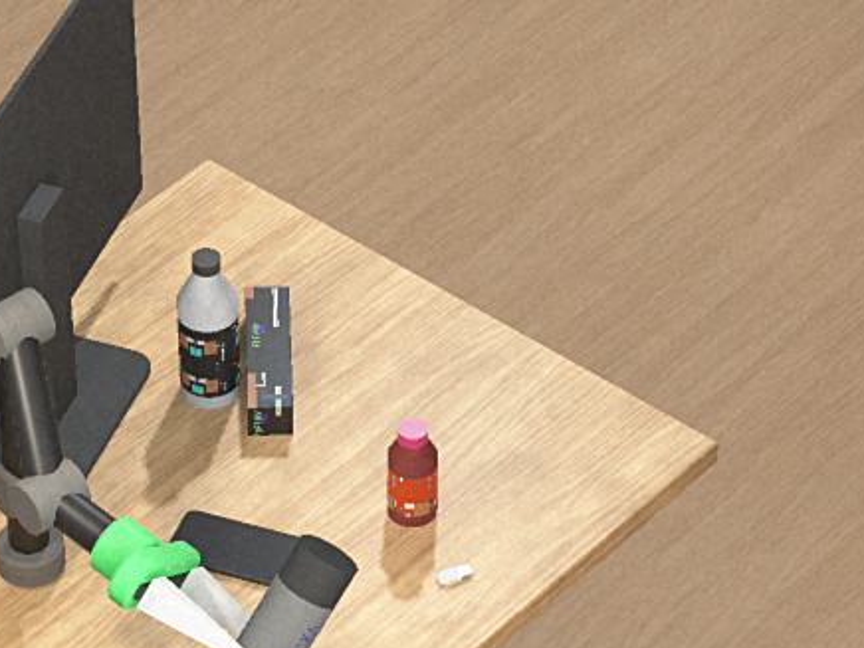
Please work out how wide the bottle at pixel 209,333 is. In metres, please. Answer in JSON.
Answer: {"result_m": 0.06}
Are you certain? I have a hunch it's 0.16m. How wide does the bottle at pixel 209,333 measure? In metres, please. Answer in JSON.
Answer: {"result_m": 0.06}
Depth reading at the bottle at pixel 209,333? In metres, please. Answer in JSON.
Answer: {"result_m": 4.13}
